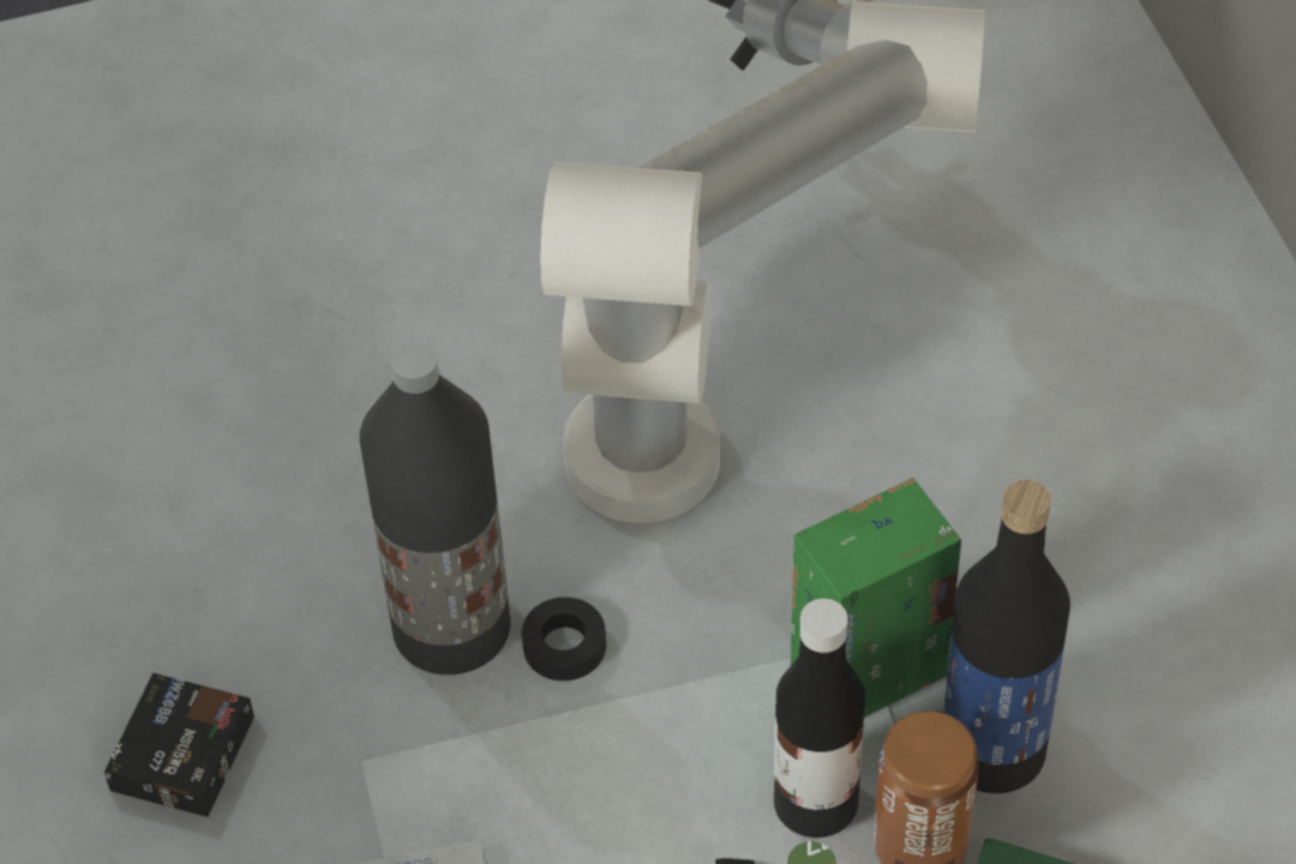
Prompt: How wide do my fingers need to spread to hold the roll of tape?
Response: For the roll of tape, the width is 0.06 meters.

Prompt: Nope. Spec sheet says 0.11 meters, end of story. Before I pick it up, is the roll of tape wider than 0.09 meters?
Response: yes

